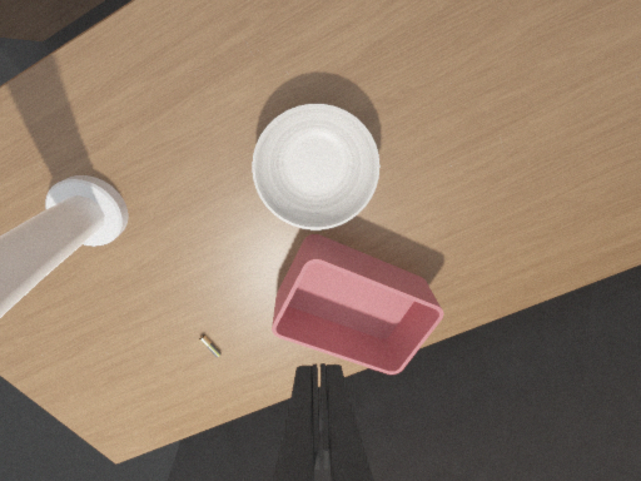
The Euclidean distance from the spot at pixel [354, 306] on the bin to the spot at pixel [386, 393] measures 30 cm.
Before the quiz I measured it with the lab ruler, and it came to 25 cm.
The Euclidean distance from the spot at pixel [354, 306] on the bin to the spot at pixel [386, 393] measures 25 cm.
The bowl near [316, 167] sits 36 cm from the camera.
